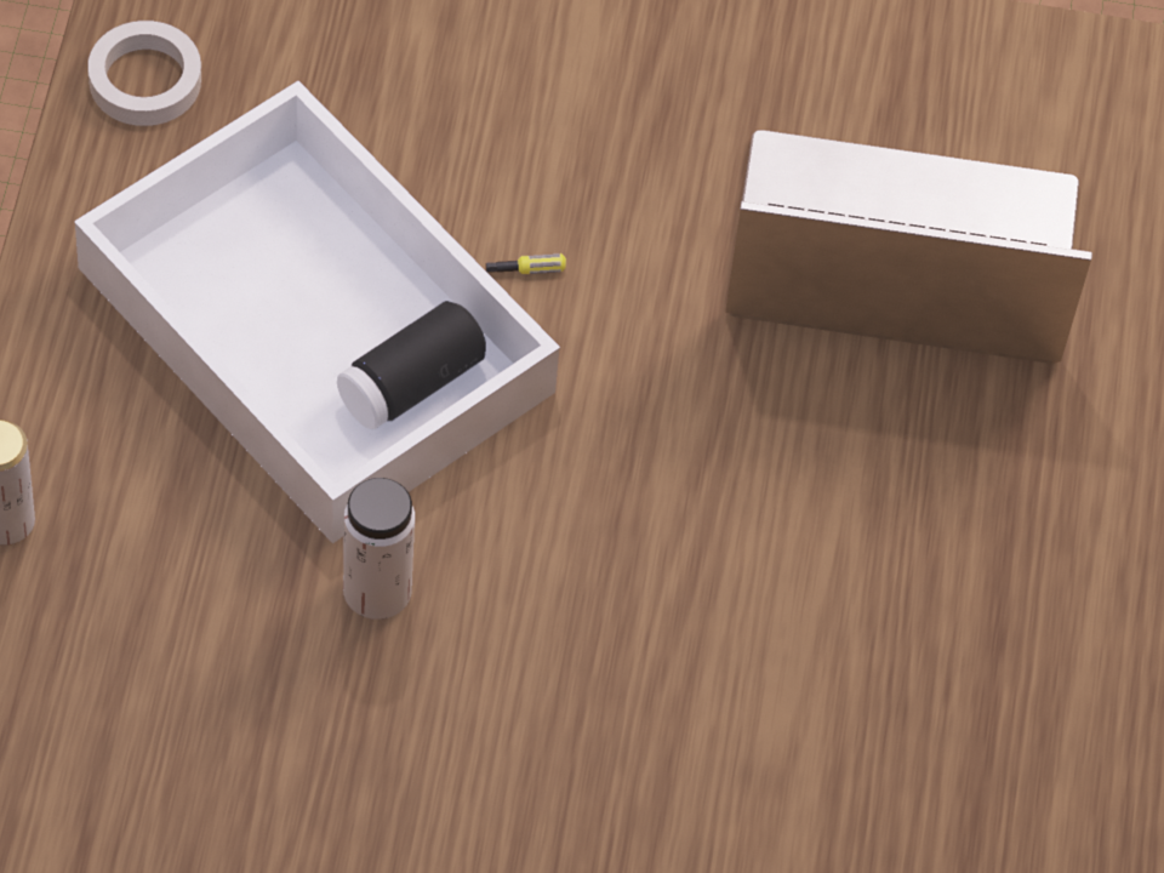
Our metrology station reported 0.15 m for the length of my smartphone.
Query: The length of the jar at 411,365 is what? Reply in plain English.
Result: Looks like 0.14 m.
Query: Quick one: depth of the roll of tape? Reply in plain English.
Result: Depth: 4.14 m.
